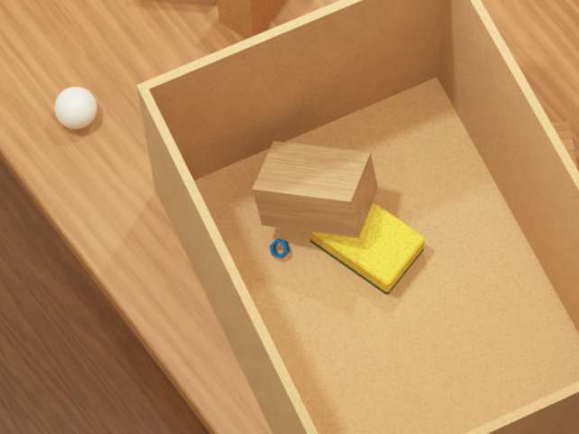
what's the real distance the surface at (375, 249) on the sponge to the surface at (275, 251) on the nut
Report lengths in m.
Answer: ~0.1 m
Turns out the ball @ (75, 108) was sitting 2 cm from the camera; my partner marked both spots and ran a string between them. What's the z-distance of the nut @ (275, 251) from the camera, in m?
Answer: ~1.94 m
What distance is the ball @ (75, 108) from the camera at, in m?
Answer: About 1.97 m, going by the photo. Is 2 cm a typo?
